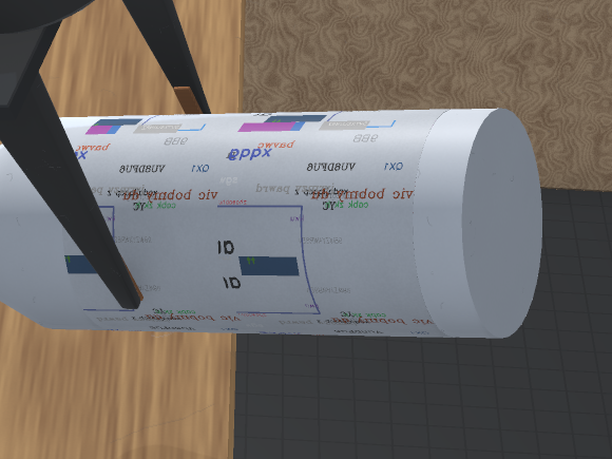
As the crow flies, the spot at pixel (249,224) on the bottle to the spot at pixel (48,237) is 69 millimetres.
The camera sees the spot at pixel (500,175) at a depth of 805 millimetres.
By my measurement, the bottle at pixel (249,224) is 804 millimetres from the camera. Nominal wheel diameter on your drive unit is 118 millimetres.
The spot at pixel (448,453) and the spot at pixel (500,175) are 1402 millimetres apart.
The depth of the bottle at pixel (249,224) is 804 millimetres.
